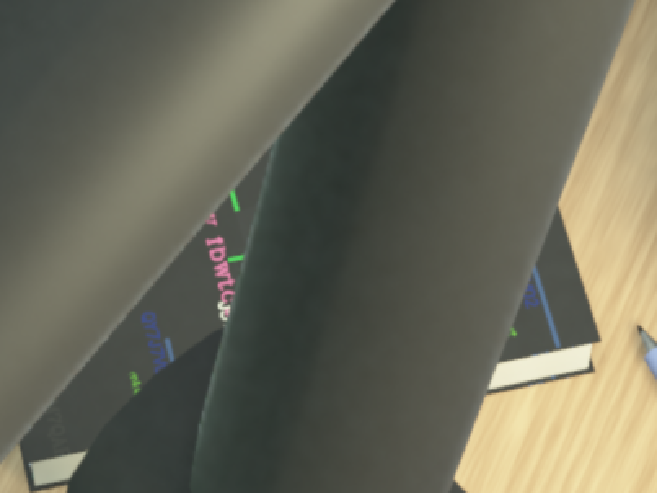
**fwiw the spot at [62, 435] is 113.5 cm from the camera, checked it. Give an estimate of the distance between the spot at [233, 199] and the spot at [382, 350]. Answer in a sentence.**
From the spot at [233, 199] to the spot at [382, 350] it is 38.7 cm.

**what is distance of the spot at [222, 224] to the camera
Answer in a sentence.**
The camera sees the spot at [222, 224] at a depth of 117.4 cm.

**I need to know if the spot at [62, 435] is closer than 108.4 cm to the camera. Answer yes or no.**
no

